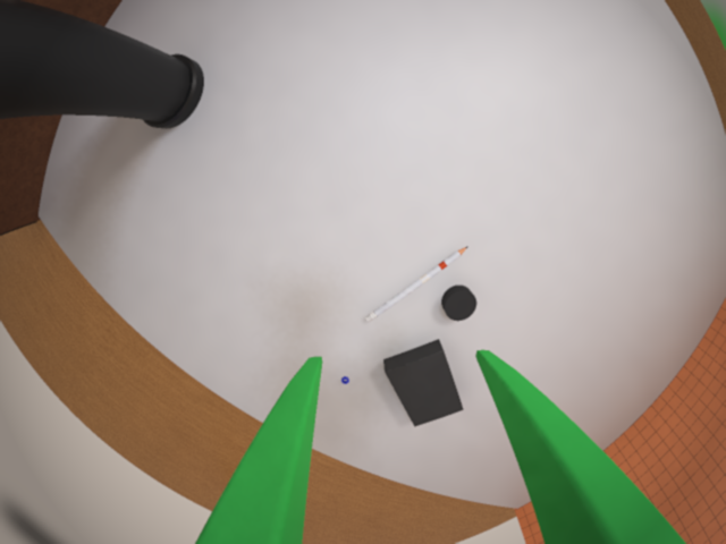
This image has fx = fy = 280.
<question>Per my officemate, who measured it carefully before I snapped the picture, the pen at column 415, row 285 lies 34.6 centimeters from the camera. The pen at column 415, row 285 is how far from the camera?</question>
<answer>It's 34.6 centimeters.</answer>
